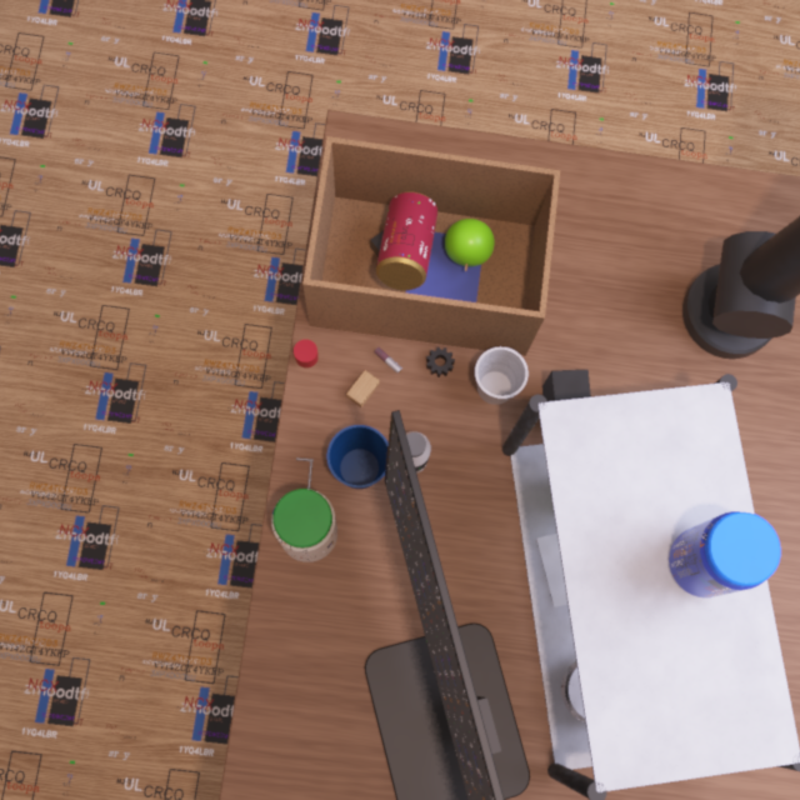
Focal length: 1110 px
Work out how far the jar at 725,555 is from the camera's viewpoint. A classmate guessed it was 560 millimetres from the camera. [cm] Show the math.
True span ≈ 7.3 cm
Edge pixels: (709, 521), (740, 590)
Apparent span = √((740 − 709)² + (590 − 521)²) = 76 px
Distance from the camera = focal length × true span ÷ apparent span = 1110 × 7.3 ÷ 76 = 106.6 cm
